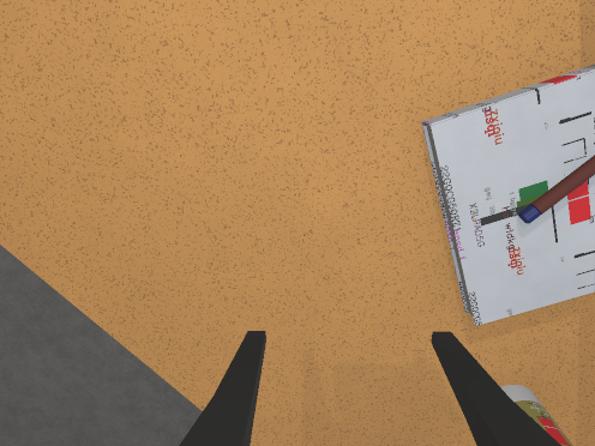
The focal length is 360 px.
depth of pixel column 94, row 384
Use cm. 141.8 cm
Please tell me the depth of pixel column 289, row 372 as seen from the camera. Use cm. 27.8 cm
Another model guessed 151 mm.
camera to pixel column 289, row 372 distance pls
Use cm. 27.8 cm
